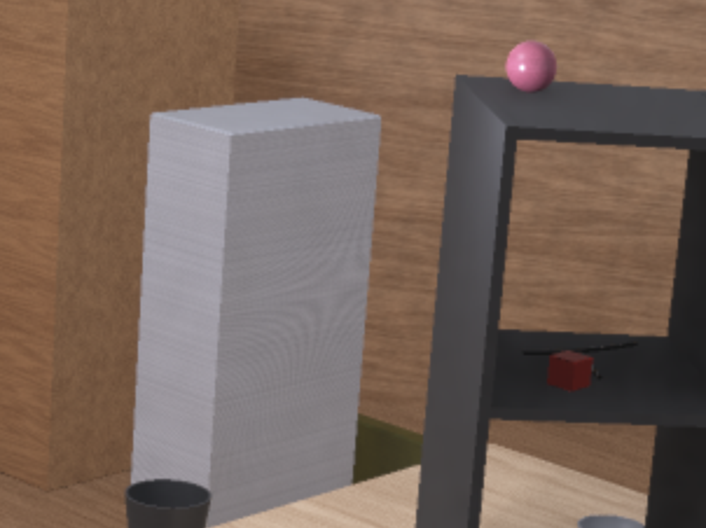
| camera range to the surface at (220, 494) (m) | 3.83 |
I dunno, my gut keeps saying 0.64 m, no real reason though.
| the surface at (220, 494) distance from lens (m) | 3.83 |
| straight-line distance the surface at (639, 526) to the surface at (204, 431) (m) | 1.28 |
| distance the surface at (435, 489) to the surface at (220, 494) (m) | 1.5 |
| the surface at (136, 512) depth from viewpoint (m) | 2.37 |
